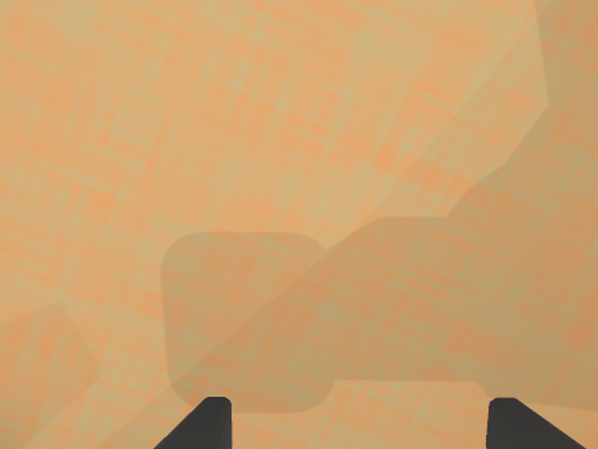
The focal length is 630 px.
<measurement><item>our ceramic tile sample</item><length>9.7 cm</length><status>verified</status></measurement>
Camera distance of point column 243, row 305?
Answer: 12.8 cm.
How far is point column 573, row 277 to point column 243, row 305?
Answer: 6.6 cm.
